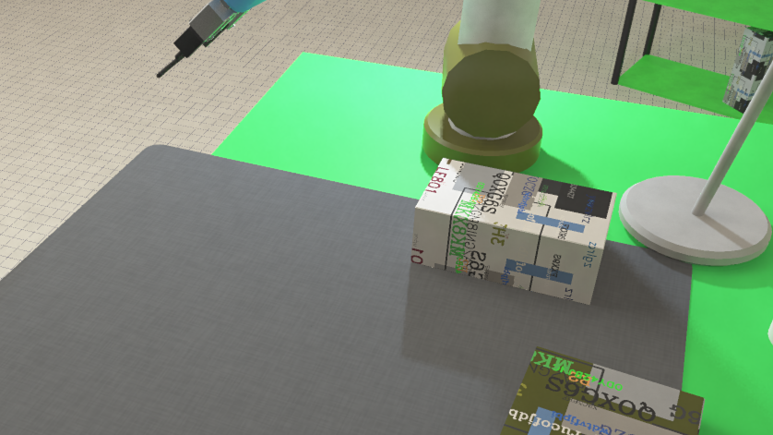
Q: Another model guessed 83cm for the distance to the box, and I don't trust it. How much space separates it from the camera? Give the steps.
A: Real size ~ 17.0 cm
Endpoints: (417, 204), (603, 249)
Size in the image = sqrt((603 - 417)**2 + (249 - 204)**2) = 191 px
Focal length ~ 870 px
Distance = focal length * real size / size in the image = 870 * 17.0 / 191 = 77.4 cm
